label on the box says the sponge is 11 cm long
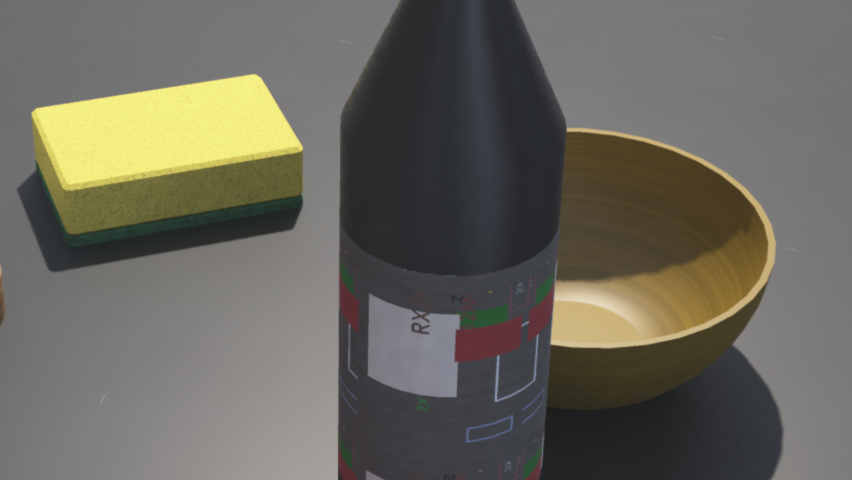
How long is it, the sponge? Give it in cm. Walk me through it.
Actual size = 11.0 cm (given)
So the length is 11.0 cm.
